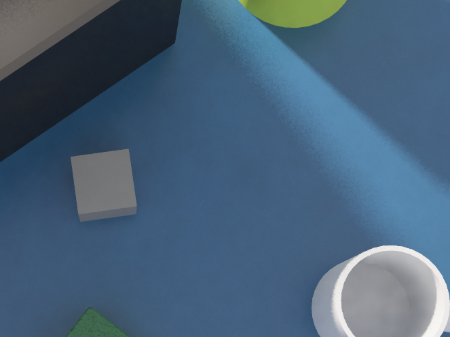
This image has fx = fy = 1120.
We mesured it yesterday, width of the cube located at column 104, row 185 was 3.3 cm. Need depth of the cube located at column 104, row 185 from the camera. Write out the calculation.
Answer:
Real span ≈ 3.3 cm (your figure)
Edges: (74, 189), (132, 181)
Span in the image = √((132 - 74)² + (189 - 181)²) = 59 px
Distance = focal length · real span / span in the image = 1120 · 3.3 / 59 = 62.6 cm
